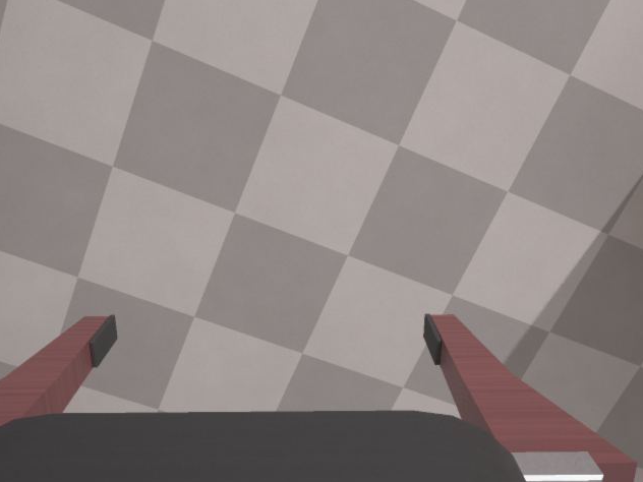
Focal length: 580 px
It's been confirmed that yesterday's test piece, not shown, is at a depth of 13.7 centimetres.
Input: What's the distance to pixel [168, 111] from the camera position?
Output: around 17.7 centimetres
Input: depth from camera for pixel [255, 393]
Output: around 21.2 centimetres
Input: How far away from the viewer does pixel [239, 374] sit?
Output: around 20.9 centimetres
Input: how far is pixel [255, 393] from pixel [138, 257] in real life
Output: around 6.5 centimetres
